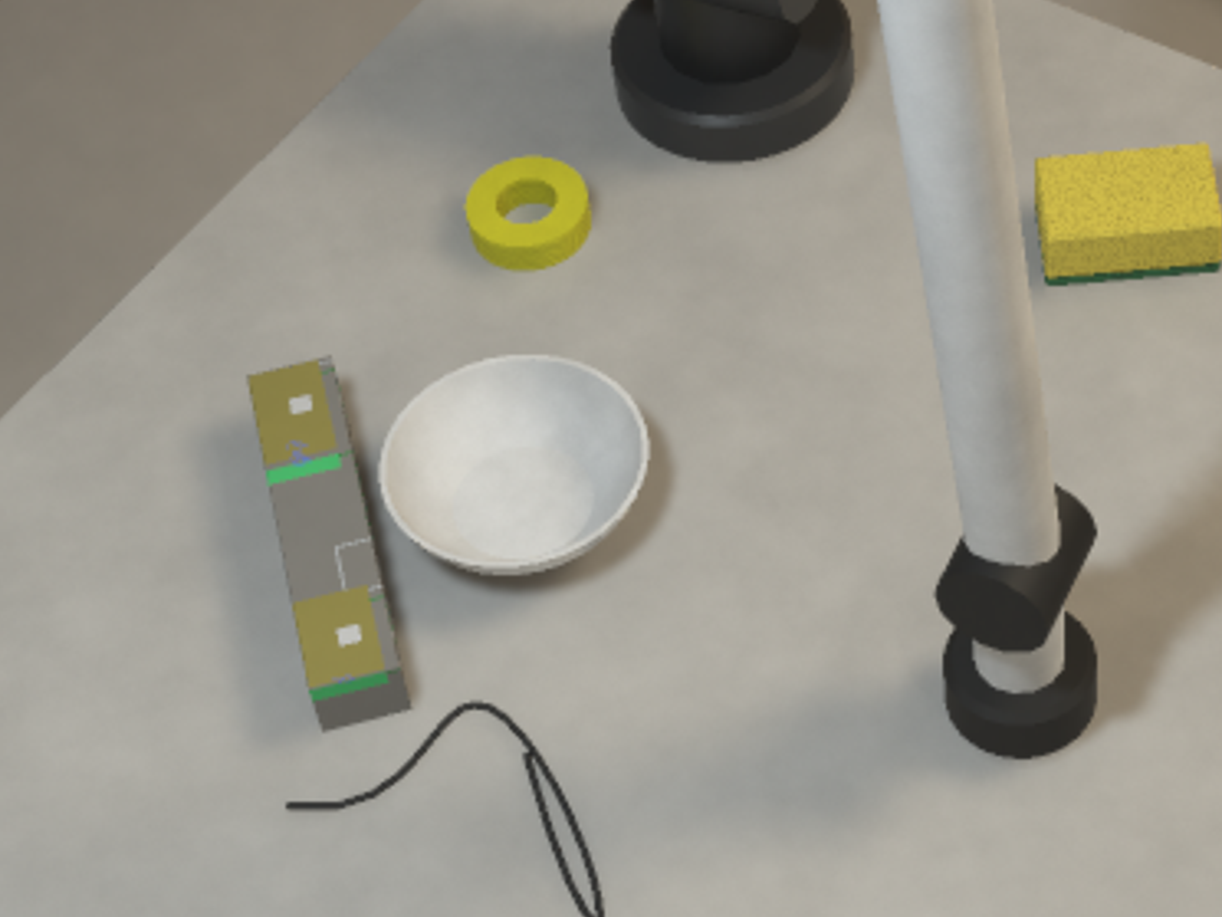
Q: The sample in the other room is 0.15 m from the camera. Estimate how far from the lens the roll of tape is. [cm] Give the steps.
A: True size ≈ 6.3 cm
Edge pixels: (468, 215), (589, 215)
Size in the image = 589 − 468 = 121 px
Focal length ≈ 3300 px
Depth = focal length × true size ÷ size in the image = 3300 × 6.3 ÷ 121 = 171.8 cm
